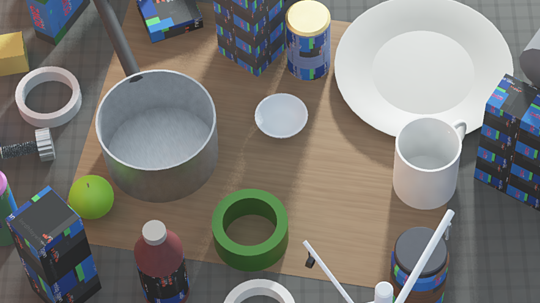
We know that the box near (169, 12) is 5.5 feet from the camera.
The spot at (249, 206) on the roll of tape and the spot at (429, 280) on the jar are 0.8 feet apart.
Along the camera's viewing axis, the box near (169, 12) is 5.5 feet out.
